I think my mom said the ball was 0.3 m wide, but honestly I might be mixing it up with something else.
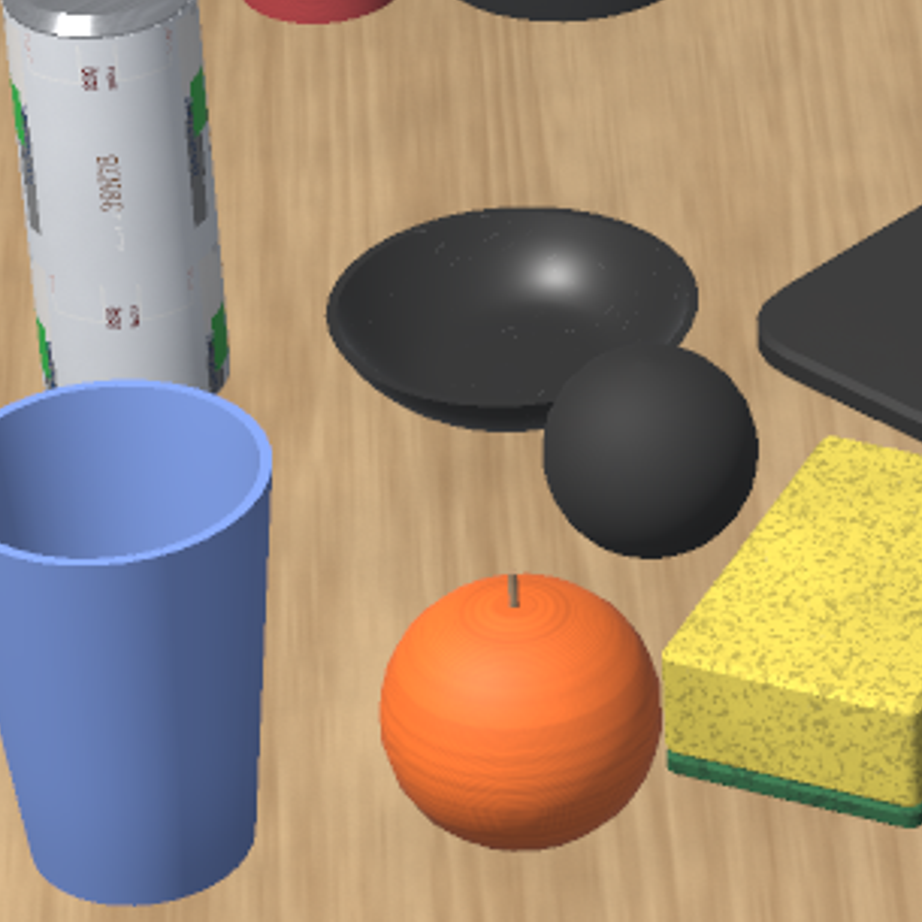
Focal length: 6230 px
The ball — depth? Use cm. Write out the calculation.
Actual size ≈ 5.7 cm
Endpoints: (574, 525), (723, 376)
Apparent size = sqrt((723 - 574)^2 + (525 - 376)^2) = 211 px
Depth = focal length * actual size / apparent size = 6230 * 5.7 / 211 = 168.3 cm
